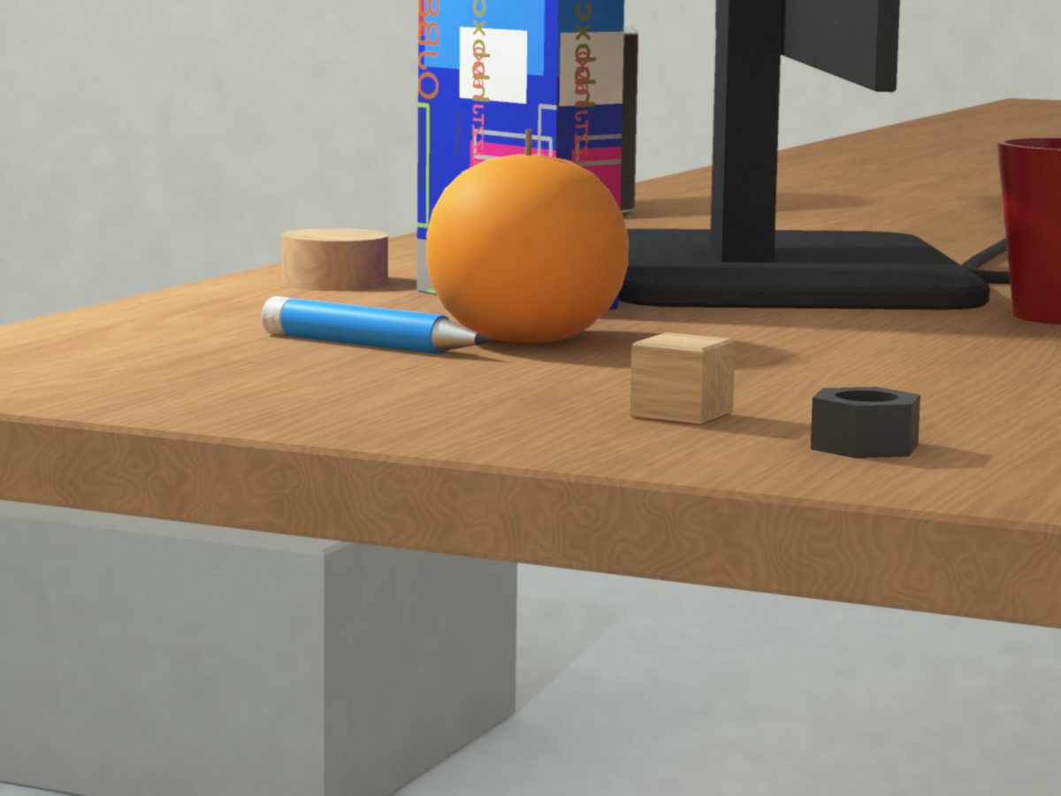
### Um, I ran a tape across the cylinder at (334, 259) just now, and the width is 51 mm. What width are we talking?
51 mm.

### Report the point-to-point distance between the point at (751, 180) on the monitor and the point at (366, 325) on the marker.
286 mm.

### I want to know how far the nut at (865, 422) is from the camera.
864 mm.

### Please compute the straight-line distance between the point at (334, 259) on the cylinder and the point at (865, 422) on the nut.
435 mm.

